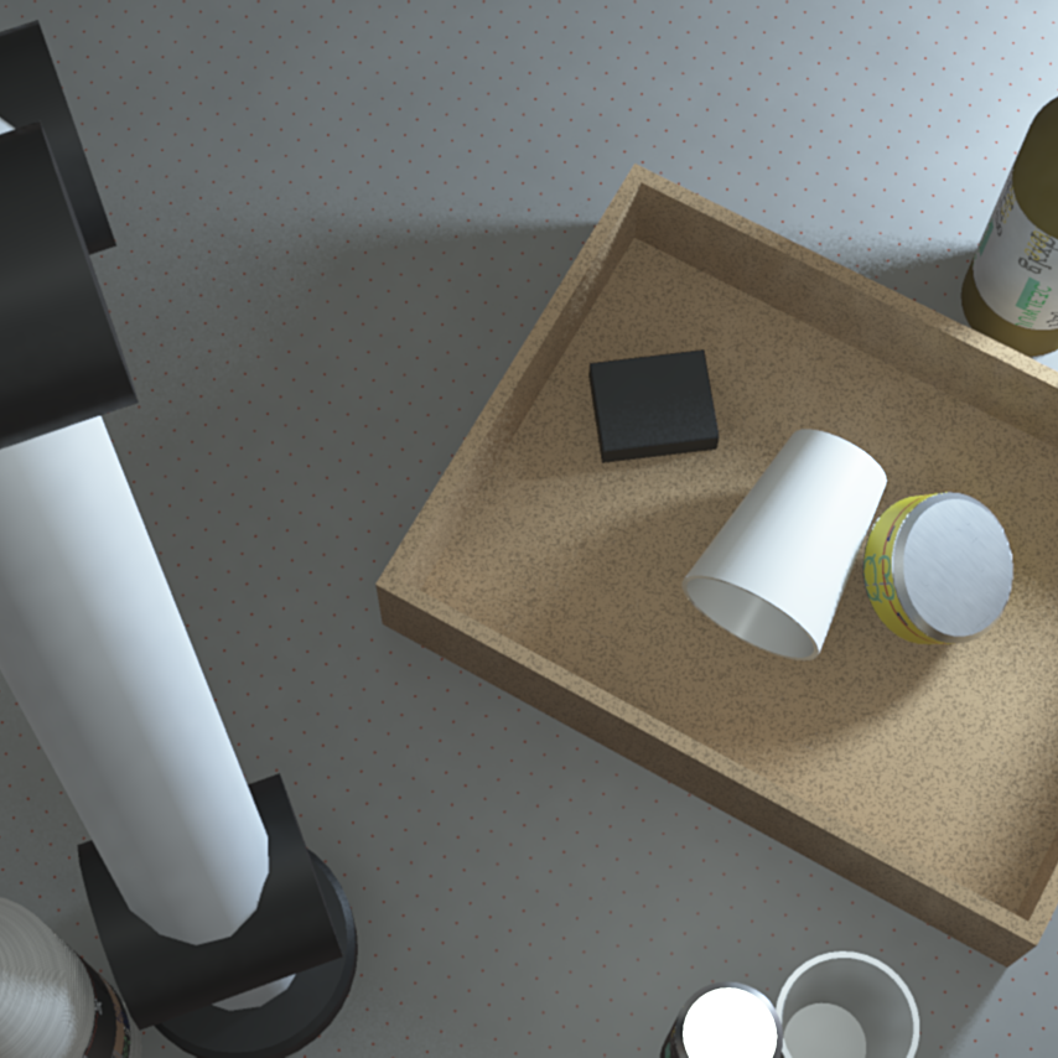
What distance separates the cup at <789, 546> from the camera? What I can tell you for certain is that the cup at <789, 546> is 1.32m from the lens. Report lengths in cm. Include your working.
Distance from the camera = 132.0 cm (your figure)
So the depth is 132.0 cm.
